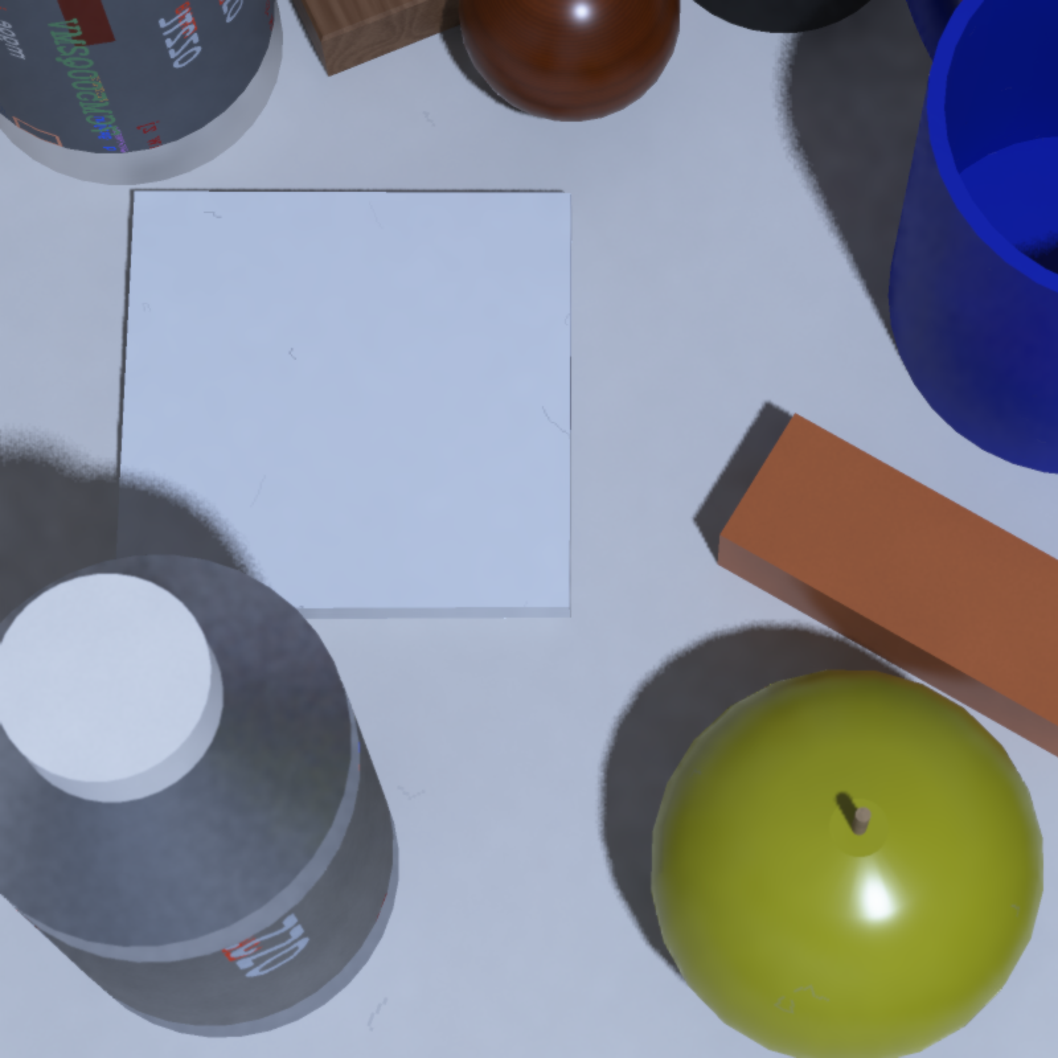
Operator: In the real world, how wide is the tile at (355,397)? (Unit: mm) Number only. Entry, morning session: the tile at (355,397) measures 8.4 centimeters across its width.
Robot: 84
